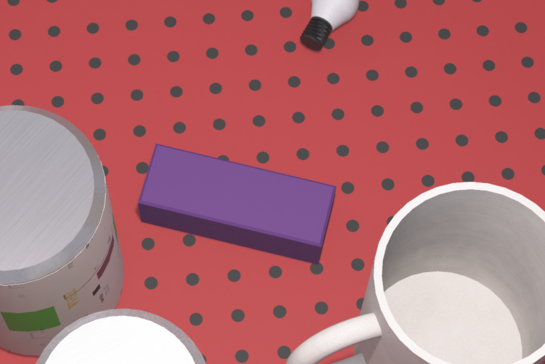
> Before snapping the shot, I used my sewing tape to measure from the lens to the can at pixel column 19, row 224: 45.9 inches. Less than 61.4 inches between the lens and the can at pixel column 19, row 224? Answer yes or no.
Yes.
